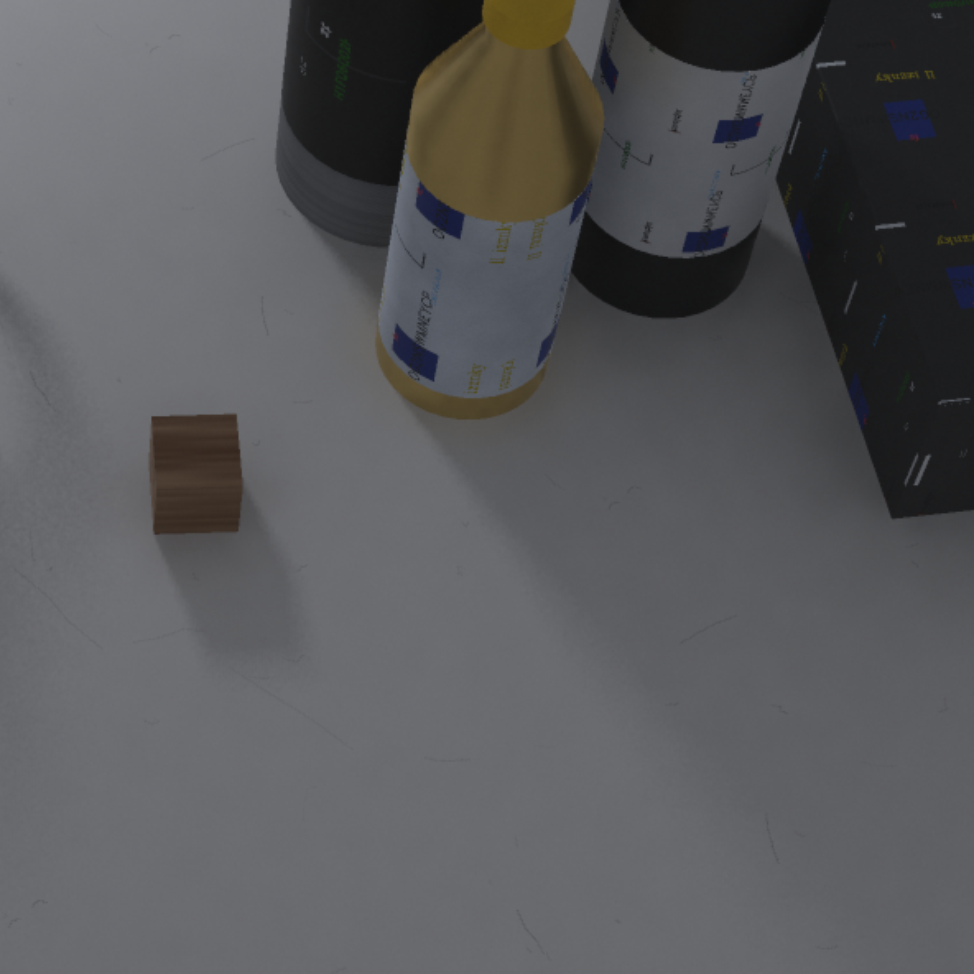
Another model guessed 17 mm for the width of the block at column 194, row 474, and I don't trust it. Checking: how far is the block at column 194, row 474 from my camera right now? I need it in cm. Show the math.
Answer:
Physical size ≈ 3.3 cm
Opposite edges: (150, 475), (241, 472)
Size in pixels = √((241 - 150)² + (475 - 472)²) = 91 px
Focal length ≈ 3080 px
Distance from the camera = focal length × physical size / size in pixels = 3080 × 3.3 / 91 = 111.7 cm
